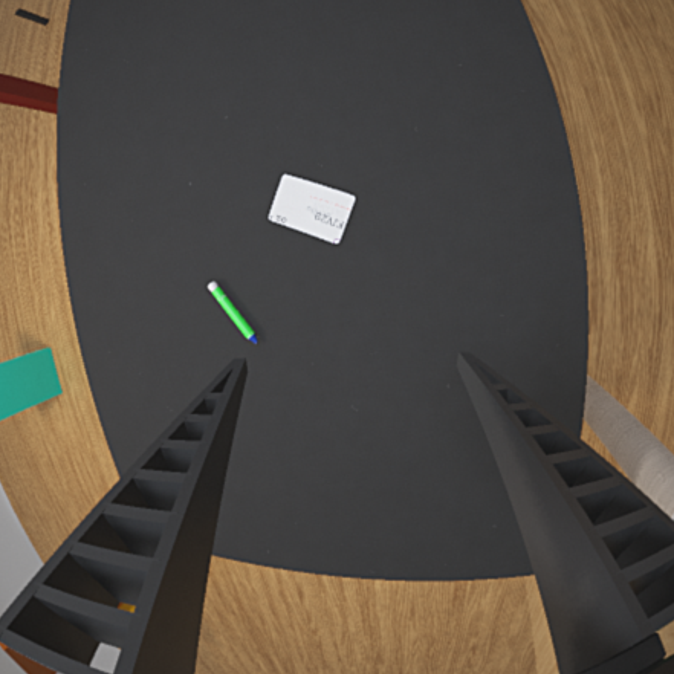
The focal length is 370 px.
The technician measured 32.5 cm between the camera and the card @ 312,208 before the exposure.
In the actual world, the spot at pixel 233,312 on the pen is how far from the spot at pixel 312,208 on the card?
13 cm
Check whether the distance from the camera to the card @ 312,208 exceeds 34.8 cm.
Nope
